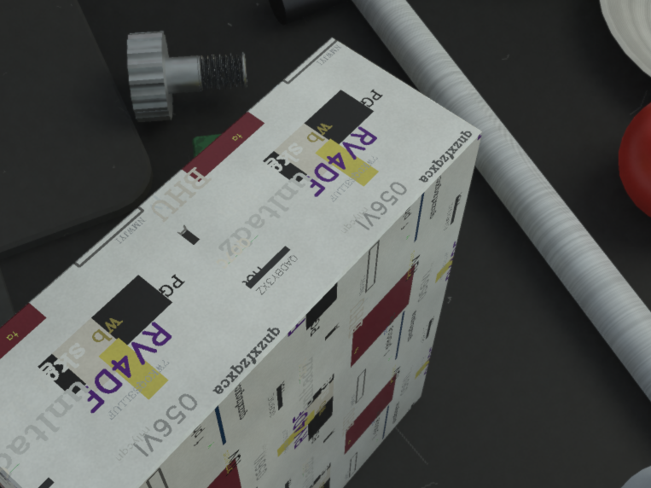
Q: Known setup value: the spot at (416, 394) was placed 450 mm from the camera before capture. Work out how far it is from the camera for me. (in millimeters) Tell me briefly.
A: It's 450mm.
